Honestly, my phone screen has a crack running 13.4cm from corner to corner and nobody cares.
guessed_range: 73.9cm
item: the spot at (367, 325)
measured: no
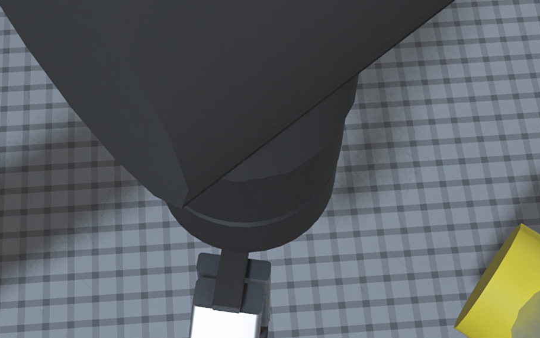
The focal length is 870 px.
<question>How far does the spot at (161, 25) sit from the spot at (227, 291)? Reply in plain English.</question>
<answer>The distance from the spot at (227, 291) to the spot at (161, 25) is 17.5cm.</answer>
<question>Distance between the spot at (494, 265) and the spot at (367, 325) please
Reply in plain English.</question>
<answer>A straight line from the spot at (494, 265) to the spot at (367, 325) would be 11.5cm long.</answer>
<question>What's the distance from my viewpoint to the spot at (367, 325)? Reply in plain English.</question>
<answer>In camera coordinates, the spot at (367, 325) has a depth of 59.6cm.</answer>
